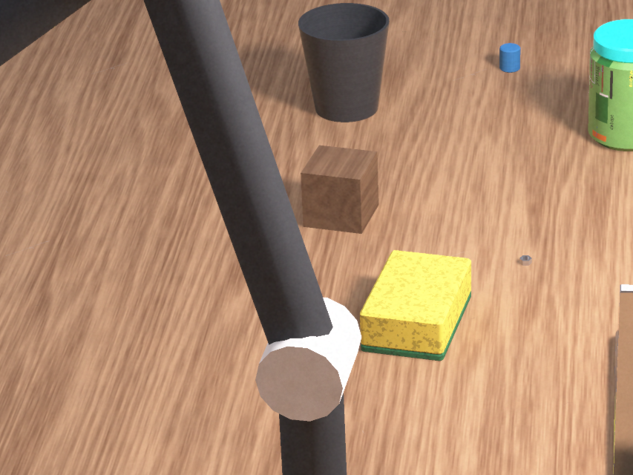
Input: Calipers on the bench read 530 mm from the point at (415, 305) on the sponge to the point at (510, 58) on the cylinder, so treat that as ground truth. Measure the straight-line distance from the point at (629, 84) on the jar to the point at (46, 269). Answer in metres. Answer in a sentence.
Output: It comes to 0.58 m.
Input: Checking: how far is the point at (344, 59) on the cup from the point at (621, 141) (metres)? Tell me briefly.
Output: Straight line: 0.28 m.
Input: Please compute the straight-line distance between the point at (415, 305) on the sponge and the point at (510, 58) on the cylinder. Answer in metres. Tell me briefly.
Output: From what you told me, 0.53 m.
